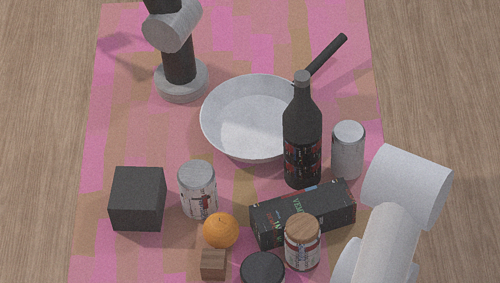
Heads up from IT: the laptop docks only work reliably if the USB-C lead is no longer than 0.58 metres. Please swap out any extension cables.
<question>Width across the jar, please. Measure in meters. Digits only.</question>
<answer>0.07</answer>
